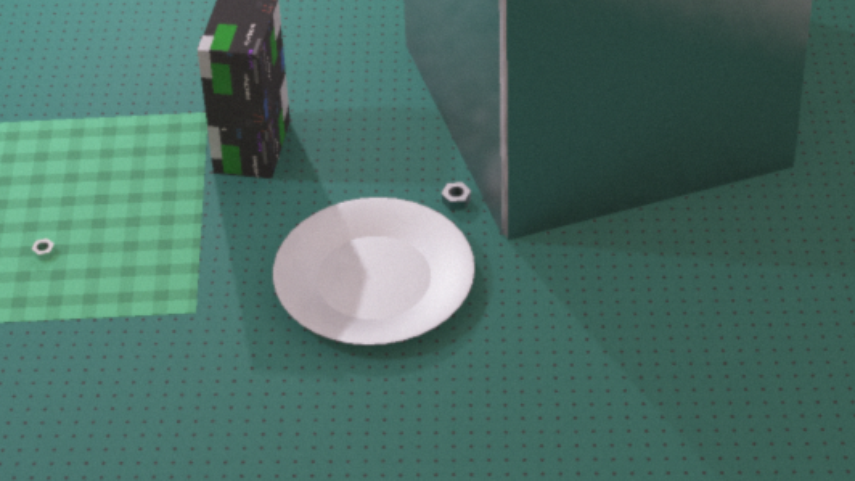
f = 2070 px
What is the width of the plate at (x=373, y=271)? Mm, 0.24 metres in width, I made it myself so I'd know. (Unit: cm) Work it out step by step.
Physical size = 24.0 cm (as stated)
So the width is 24.0 cm.
